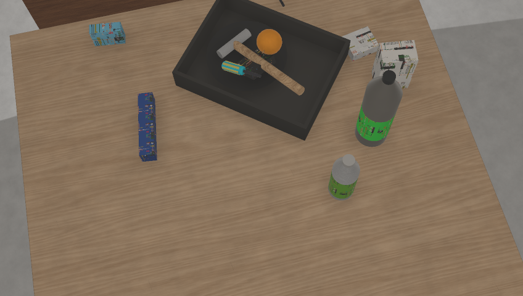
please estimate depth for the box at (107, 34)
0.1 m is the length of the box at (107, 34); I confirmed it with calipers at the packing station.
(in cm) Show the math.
Actual span ≈ 10.0 cm (given)
Edges: (90, 35), (124, 32)
Apparent span = √((124 − 90)² + (35 − 32)²) = 34 px
Focal length ≈ 650 px
Distance = focal length × actual span / apparent span = 650 × 10.0 / 34 = 191.2 cm
